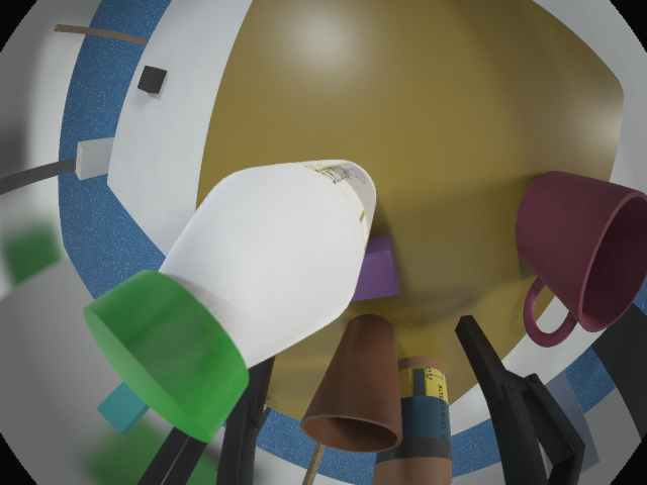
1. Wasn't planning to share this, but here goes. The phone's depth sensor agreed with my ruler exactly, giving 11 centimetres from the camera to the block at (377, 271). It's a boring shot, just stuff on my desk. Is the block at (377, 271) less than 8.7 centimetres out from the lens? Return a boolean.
False
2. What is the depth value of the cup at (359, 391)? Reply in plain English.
The depth of the cup at (359, 391) is 8.7 centimetres.
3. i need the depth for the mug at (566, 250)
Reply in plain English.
The range from the camera to the mug at (566, 250) is 5.8 centimetres.
